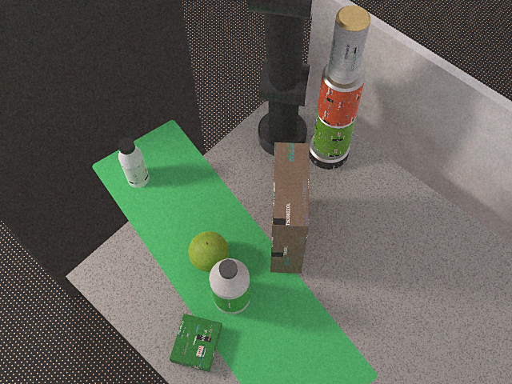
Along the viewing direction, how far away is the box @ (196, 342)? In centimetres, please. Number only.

101.5

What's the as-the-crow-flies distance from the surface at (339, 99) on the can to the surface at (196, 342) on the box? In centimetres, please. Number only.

49

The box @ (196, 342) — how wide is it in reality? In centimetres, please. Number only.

7.3

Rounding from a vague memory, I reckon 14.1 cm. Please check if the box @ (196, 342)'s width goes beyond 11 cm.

Nope

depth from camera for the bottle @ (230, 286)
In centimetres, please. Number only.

96.7

